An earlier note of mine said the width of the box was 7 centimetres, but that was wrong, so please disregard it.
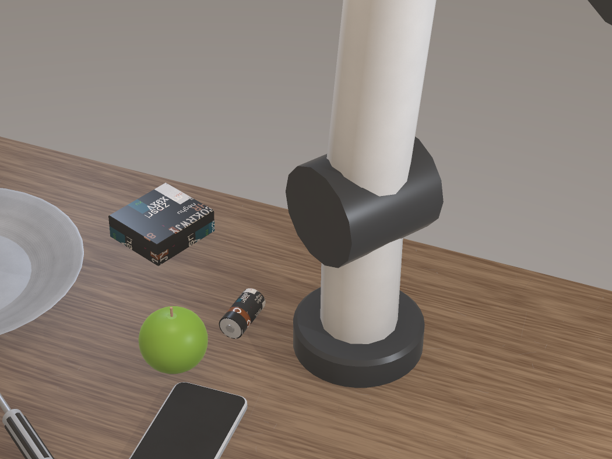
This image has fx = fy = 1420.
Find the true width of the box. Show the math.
Depth ≈ 150.3 cm
Opposite edges: (125, 246), (197, 200)
Size in pixels = √((197 - 125)² + (246 - 200)²) = 85 px
Real size = depth × size in pixels / focal length = 150.3 × 85 / 1420 = 9.0 cm
